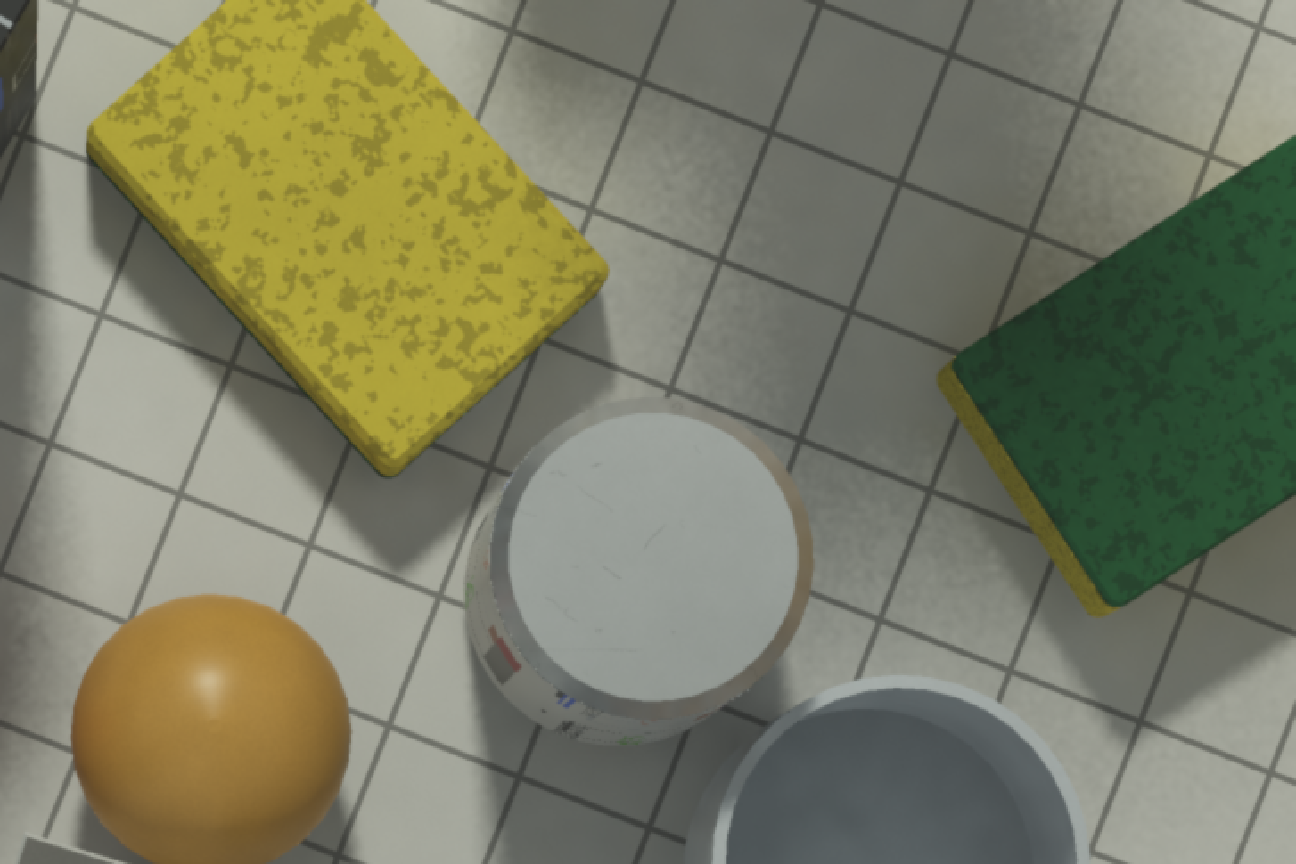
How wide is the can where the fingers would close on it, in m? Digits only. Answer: 0.07
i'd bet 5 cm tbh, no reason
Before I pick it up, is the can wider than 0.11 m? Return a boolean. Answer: False
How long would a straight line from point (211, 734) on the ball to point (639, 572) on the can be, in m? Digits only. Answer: 0.11
